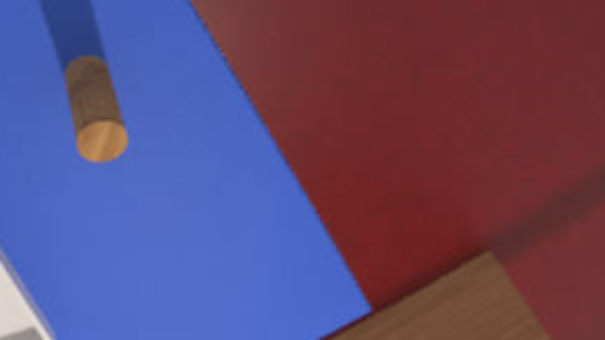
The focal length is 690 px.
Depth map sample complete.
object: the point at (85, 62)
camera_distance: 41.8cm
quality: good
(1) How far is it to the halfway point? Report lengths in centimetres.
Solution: 20.9 centimeters
